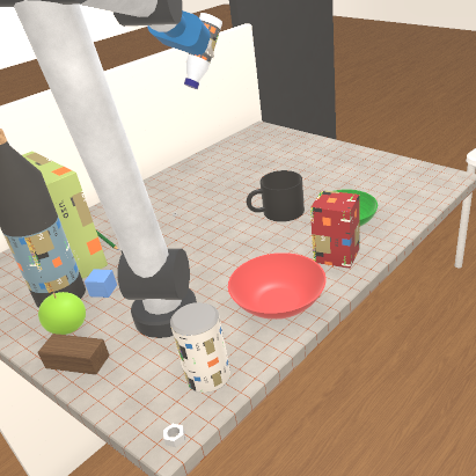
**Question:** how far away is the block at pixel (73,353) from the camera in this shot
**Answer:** 82.4cm

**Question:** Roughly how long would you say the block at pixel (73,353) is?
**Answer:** 9.8cm

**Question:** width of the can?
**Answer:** 6.2cm

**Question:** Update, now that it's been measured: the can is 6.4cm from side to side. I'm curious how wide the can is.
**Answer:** 6.4cm

